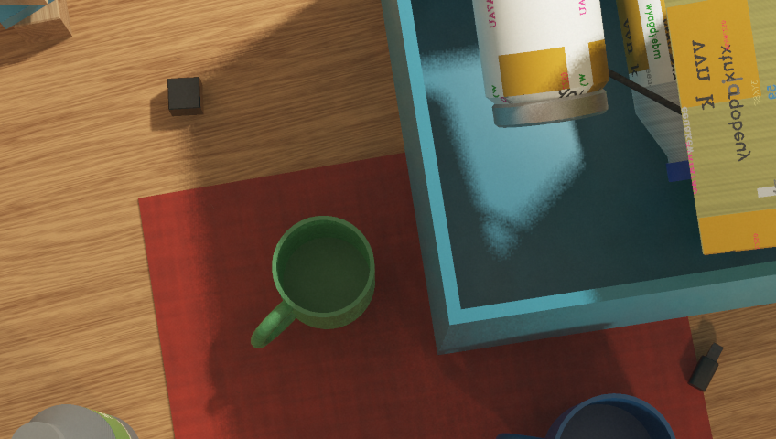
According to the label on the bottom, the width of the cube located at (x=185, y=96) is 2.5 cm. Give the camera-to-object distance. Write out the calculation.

Actual size = 2.5 cm, as given
Edge pixels: (169, 97), (202, 95)
Size in pixels = sqrt((202 - 169)^2 + (97 - 95)^2) = 33 px
Focal length: about 1700 px
Depth = focal length * actual size / size in pixels = 1700 * 2.5 / 33 = 128.8 cm
